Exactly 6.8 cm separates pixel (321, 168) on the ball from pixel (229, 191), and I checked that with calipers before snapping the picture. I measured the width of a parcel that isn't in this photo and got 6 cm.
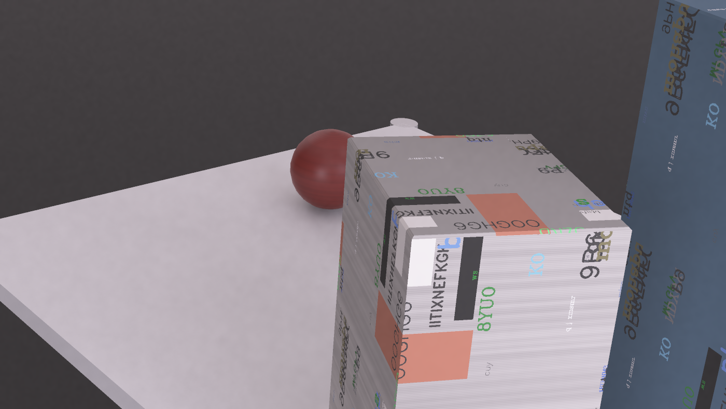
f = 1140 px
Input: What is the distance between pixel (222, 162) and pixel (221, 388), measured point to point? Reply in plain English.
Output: Straight line: 189.1 cm.
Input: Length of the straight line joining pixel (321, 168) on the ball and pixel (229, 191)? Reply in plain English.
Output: 6.8 cm
